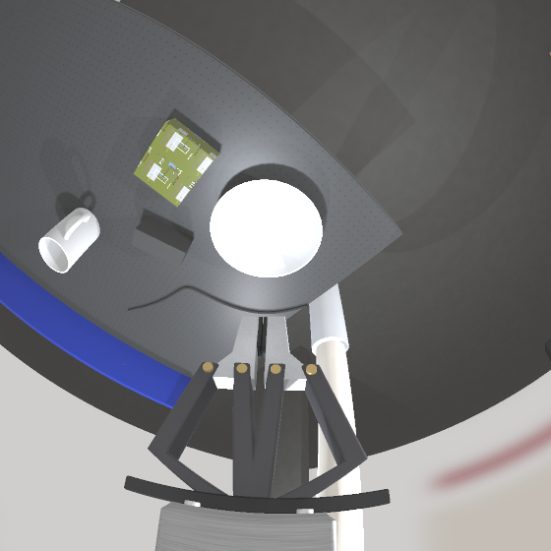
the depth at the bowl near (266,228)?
I'd say 43.6 centimeters.
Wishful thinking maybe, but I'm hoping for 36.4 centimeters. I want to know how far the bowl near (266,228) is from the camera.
Estimated at 43.6 centimeters.
